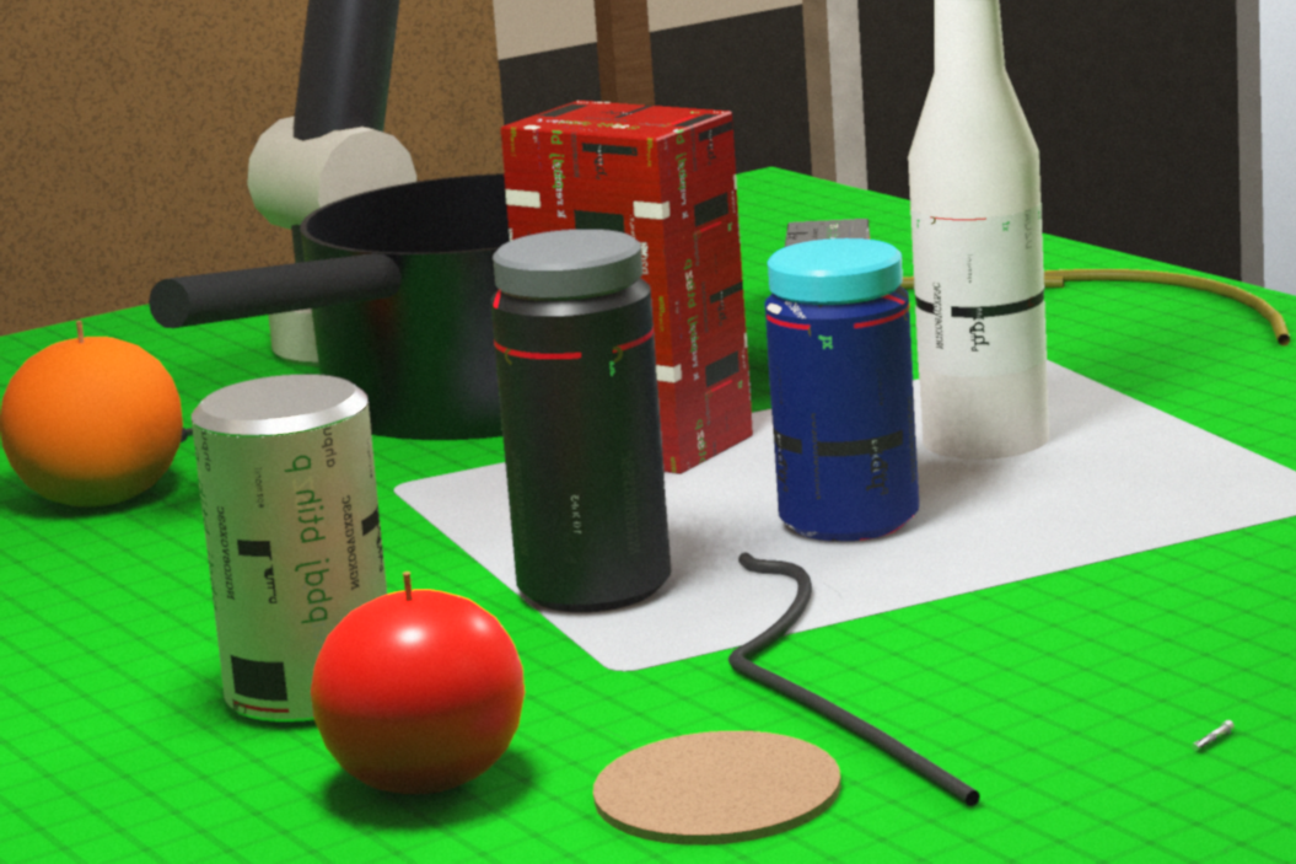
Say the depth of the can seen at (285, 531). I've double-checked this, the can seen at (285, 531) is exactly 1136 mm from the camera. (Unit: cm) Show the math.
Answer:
Depth ≈ 113.6 cm (your figure)
So the depth is 113.6 cm.
